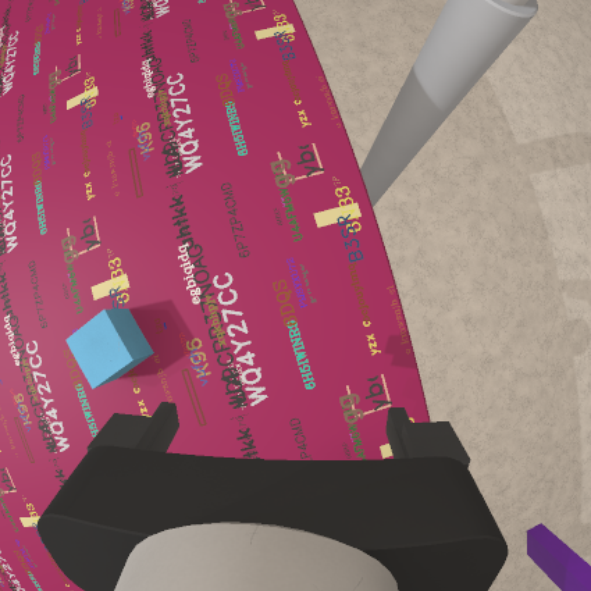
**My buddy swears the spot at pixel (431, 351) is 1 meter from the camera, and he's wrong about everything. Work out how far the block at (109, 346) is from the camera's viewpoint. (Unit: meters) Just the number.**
0.224

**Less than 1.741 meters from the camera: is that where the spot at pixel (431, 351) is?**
Yep.

